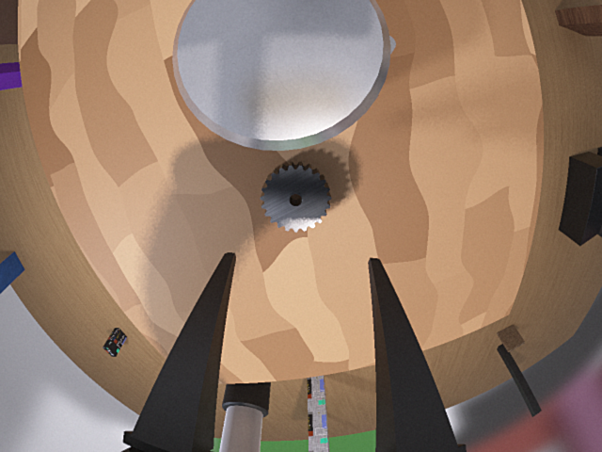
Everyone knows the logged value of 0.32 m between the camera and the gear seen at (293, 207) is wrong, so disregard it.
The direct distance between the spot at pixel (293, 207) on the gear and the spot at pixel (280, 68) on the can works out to 0.13 m.
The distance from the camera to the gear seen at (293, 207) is 0.19 m.
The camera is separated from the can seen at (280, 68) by 0.06 m.
